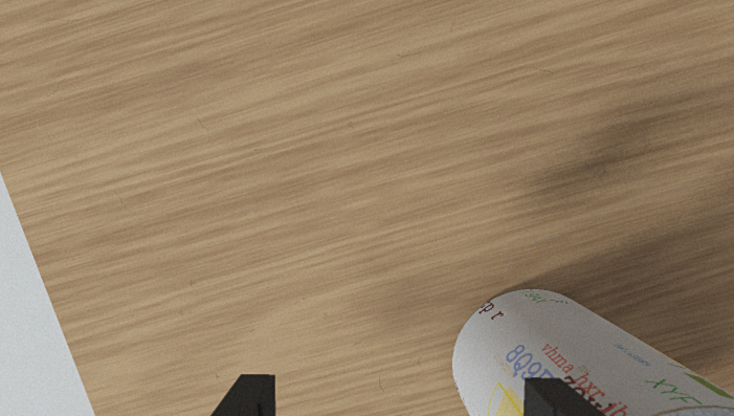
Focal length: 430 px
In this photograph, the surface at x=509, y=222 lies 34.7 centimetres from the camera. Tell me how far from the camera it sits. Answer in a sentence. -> The range from the camera to the surface at x=509, y=222 is 34.7 centimetres.
